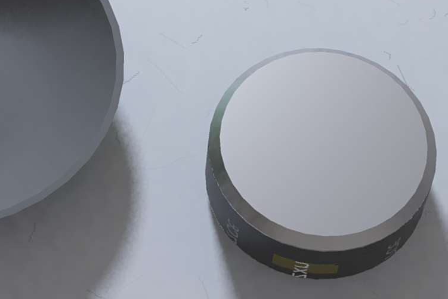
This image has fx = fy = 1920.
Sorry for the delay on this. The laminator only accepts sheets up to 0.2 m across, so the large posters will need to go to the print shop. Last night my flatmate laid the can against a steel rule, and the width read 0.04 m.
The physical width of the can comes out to 0.04 m.
